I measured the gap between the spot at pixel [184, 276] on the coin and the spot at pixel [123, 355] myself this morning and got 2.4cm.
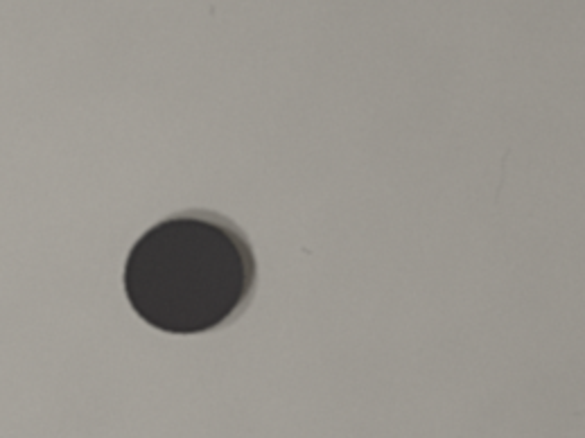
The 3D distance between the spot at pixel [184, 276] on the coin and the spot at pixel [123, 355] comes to 2.4cm.
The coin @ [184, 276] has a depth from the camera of 22.7cm.
